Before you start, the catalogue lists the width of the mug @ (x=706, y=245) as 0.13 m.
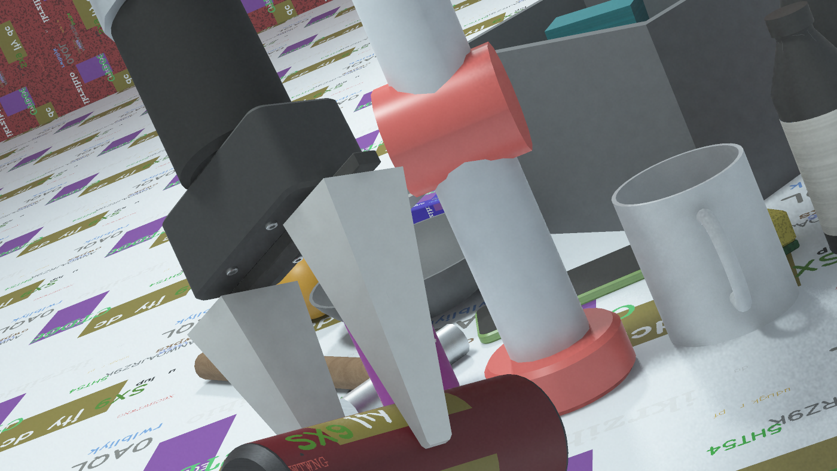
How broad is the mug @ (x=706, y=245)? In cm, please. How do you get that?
Physical span ≈ 13.0 cm (your figure)
There's nothing to calculate: the width is 13.0 cm.
